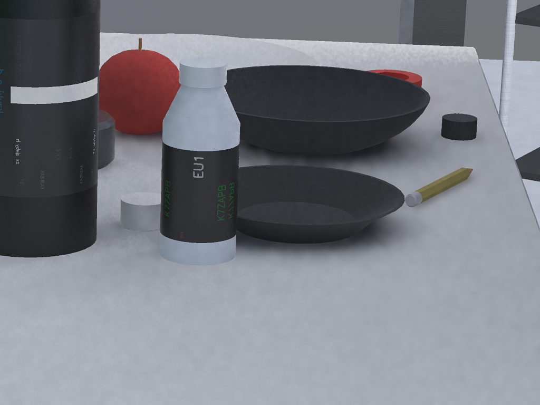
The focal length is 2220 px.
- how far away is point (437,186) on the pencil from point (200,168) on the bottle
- 0.25 meters
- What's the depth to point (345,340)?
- 1.29 meters
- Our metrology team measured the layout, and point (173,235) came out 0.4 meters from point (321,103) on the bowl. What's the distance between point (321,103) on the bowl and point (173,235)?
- 0.4 meters
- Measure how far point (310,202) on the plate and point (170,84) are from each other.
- 0.21 meters
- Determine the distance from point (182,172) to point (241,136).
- 0.27 meters
